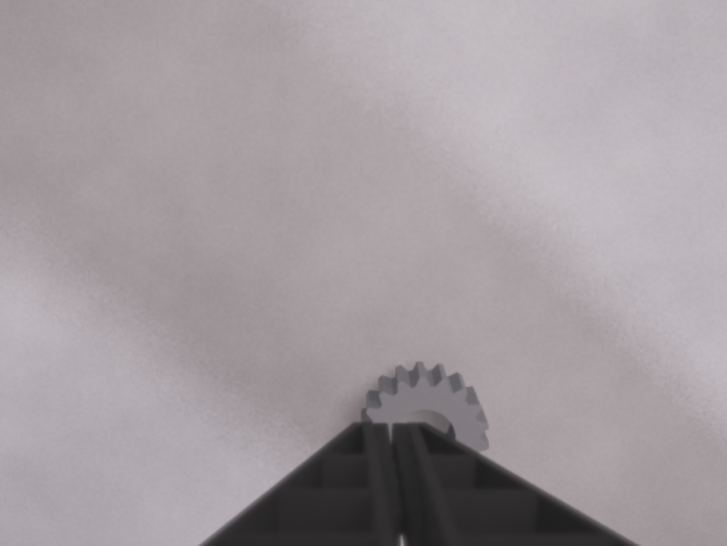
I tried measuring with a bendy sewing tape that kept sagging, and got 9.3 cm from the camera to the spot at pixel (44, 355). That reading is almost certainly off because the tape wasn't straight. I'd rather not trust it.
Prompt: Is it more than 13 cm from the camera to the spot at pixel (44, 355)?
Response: yes

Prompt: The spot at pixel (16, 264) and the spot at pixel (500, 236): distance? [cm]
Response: about 11.7 cm

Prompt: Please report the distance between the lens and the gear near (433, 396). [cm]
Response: about 18.1 cm

